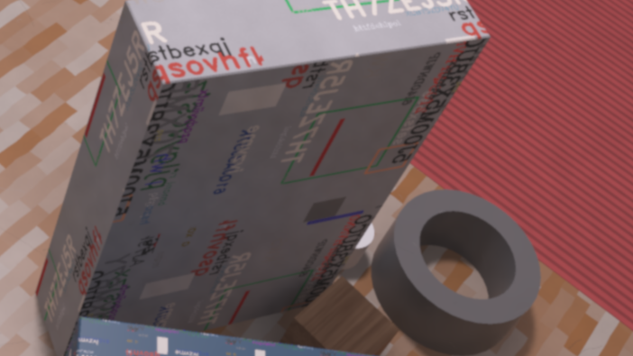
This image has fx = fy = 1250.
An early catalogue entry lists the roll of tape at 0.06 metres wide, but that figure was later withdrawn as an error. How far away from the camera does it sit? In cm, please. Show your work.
True size ≈ 11.1 cm
Edge pixels: (392, 224), (517, 321)
Size in the image = sqrt((517 - 392)^2 + (321 - 224)^2) = 158 px
Distance from the camera = focal length * true size / size in the image = 1250 * 11.1 / 158 = 87.8 cm
